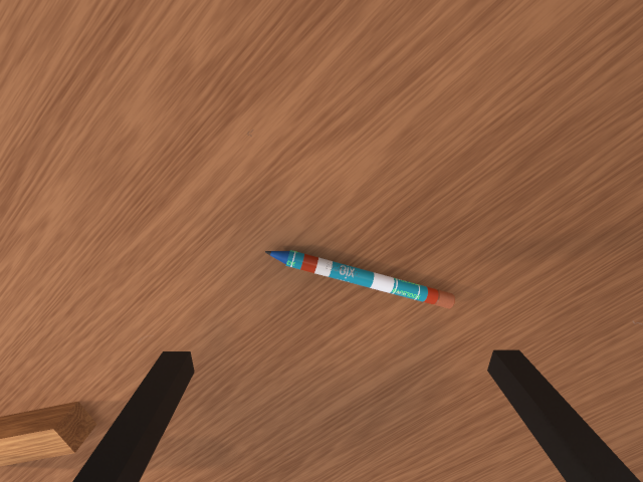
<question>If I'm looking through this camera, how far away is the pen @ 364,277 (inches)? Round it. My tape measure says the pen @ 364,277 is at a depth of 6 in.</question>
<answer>6 in.</answer>
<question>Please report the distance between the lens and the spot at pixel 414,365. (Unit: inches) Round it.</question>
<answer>7 in.</answer>
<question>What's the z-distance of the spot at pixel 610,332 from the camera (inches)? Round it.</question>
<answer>7 in.</answer>
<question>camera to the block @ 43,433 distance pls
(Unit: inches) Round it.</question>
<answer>7 in.</answer>
